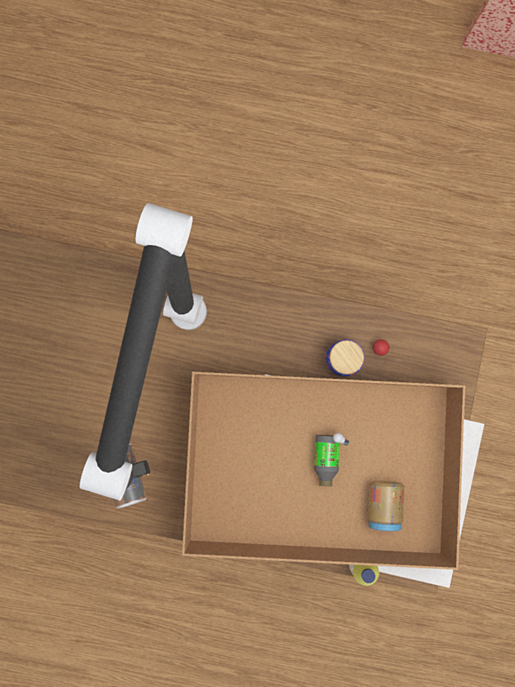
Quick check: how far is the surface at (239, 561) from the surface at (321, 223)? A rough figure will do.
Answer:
1.2m
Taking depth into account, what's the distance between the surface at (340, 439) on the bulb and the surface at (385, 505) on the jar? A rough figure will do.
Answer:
0.2m
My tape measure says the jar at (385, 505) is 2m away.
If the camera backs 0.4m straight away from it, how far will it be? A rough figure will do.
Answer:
2.4m
